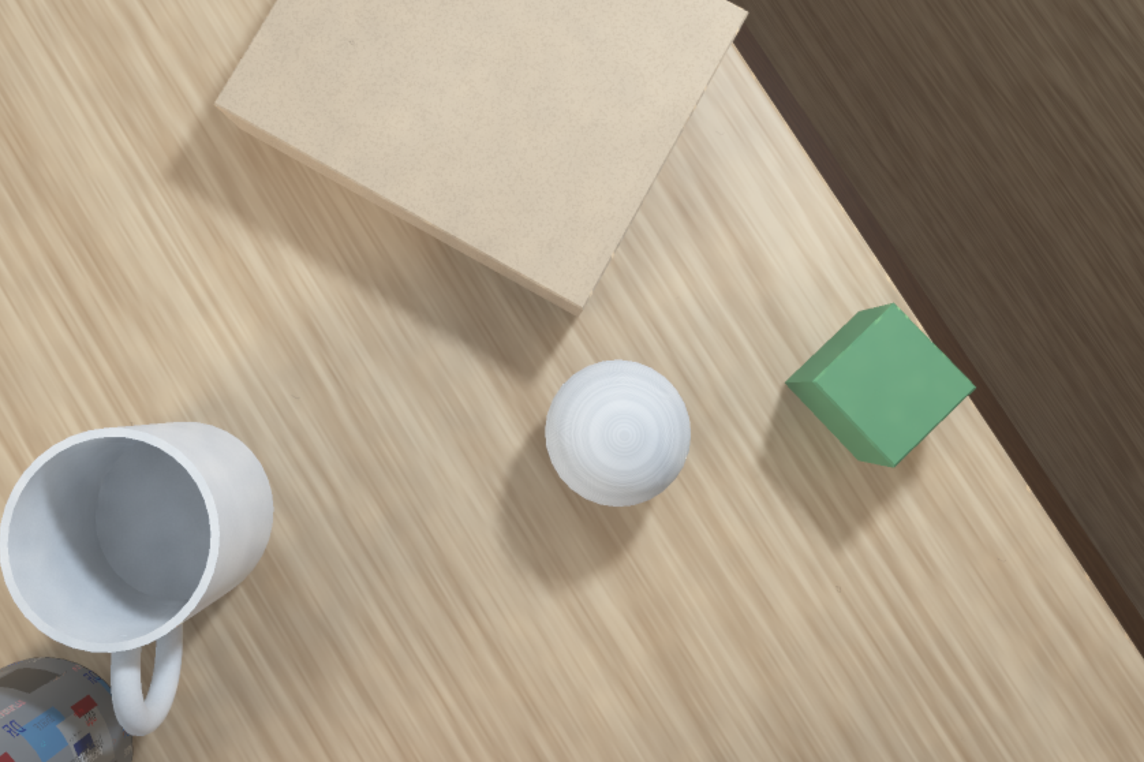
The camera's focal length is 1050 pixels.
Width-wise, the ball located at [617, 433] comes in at 5.4 centimeters.
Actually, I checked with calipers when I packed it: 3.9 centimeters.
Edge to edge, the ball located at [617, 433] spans 3.9 centimeters.
